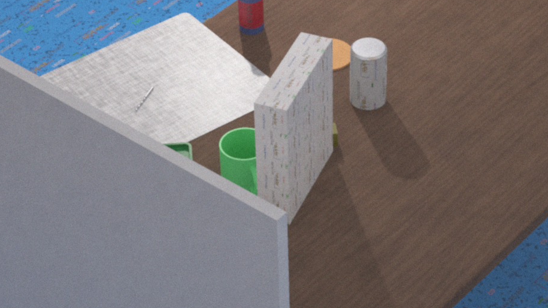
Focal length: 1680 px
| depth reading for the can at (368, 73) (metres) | 3 |
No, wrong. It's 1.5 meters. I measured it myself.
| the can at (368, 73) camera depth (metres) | 1.5 |
